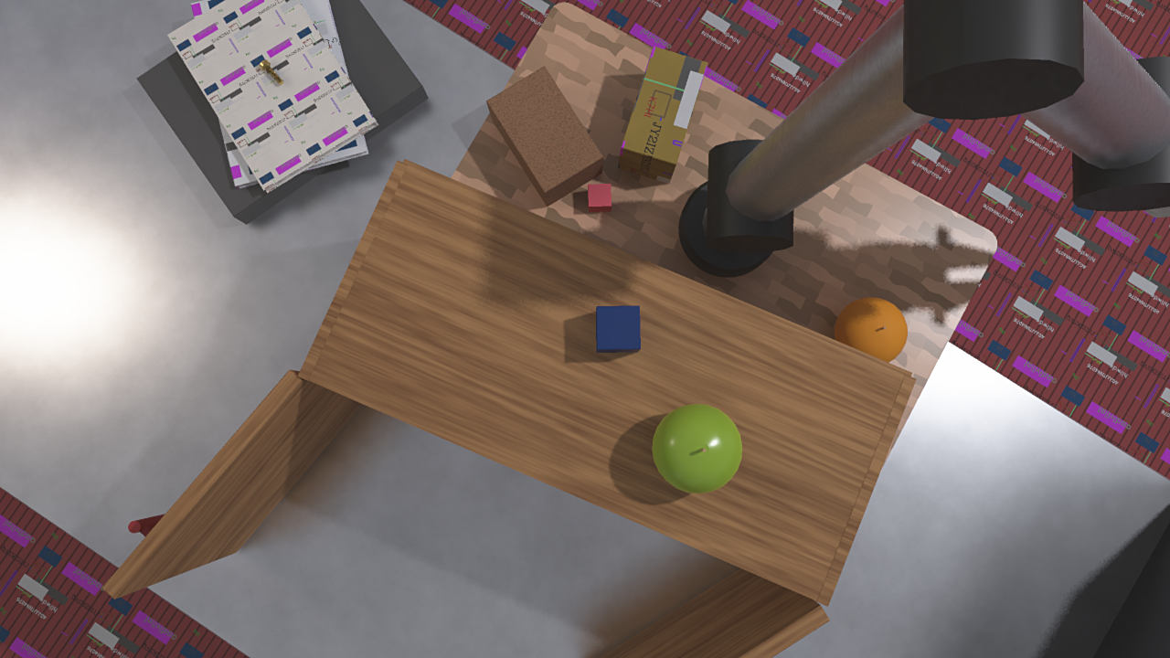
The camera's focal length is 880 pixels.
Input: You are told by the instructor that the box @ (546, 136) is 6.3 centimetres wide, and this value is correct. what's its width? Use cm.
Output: 6.3 centimetres
